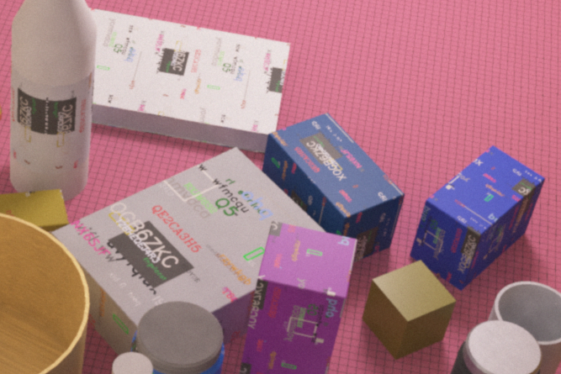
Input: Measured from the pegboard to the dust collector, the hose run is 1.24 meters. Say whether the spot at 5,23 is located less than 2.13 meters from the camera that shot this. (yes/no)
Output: yes
